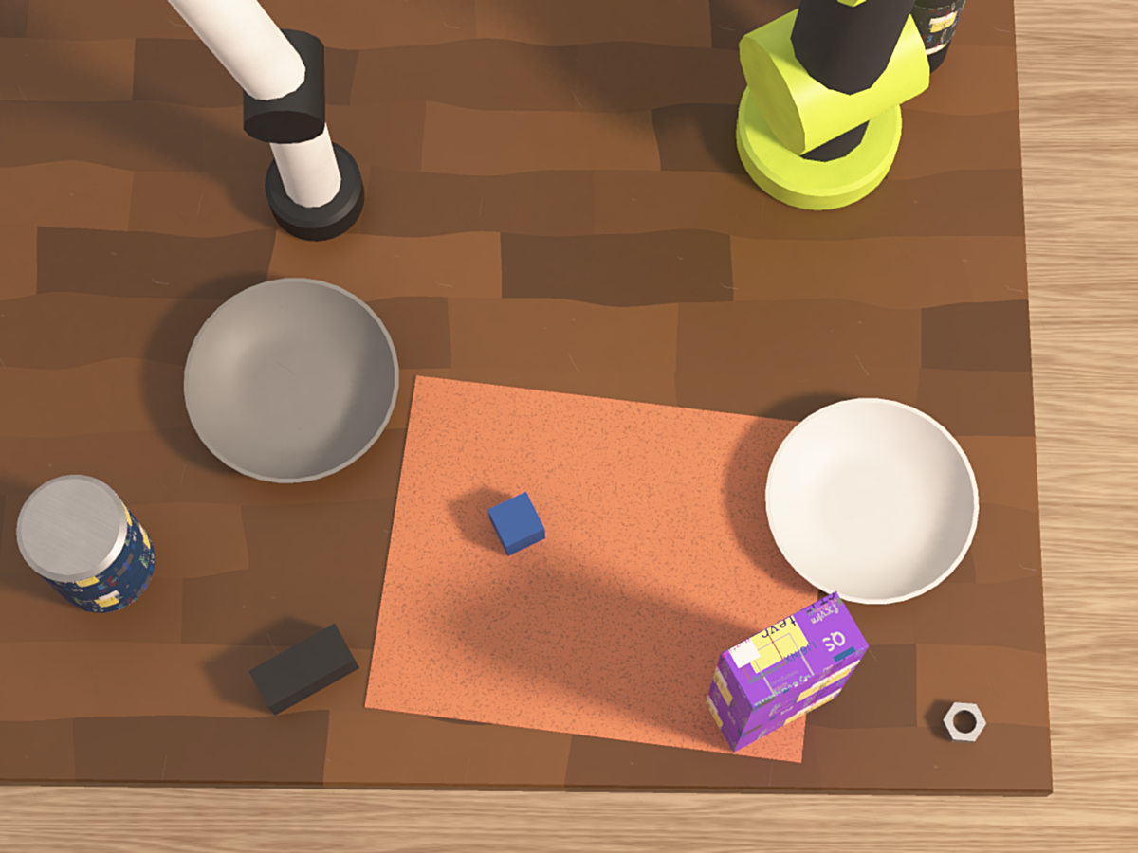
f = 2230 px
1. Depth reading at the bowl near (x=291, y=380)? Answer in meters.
Approx. 1.62 meters
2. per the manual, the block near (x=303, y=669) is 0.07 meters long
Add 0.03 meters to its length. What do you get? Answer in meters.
0.1 meters
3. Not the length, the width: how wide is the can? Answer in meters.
Approx. 0.08 meters
